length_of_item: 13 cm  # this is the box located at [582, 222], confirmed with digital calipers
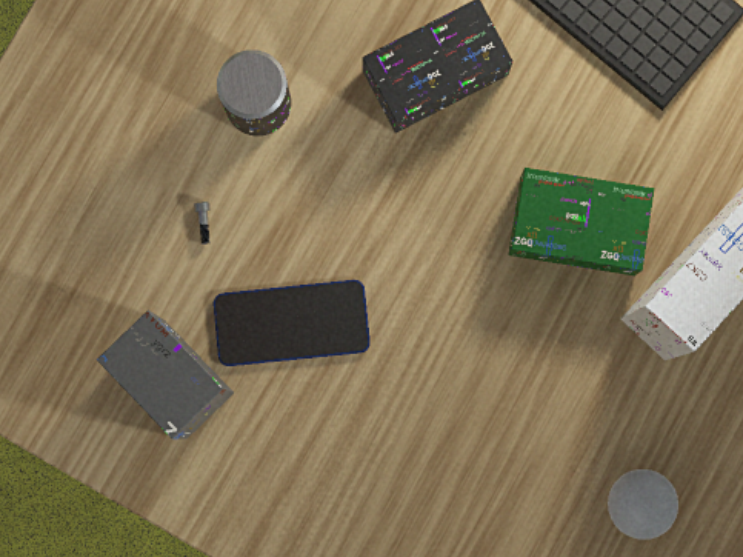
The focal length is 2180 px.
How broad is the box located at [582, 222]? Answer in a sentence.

Width-wise, the box located at [582, 222] comes in at 9 cm.

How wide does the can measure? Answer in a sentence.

For the can, the width is 7 cm.

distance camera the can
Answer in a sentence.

The camera sees the can at a depth of 210 cm.

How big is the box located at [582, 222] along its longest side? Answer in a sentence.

The overall length of the box located at [582, 222] works out to 13 cm.

